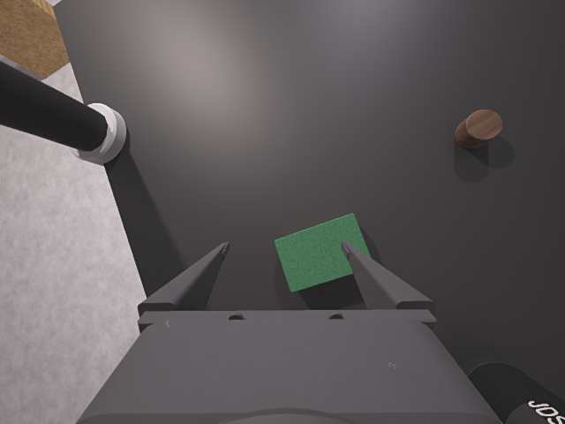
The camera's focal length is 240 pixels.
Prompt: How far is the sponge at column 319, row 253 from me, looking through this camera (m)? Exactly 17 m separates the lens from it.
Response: Roughly 0.269 m. The 17 m figure must have the wrong number or unit.

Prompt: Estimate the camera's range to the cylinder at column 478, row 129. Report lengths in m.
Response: About 0.252 m

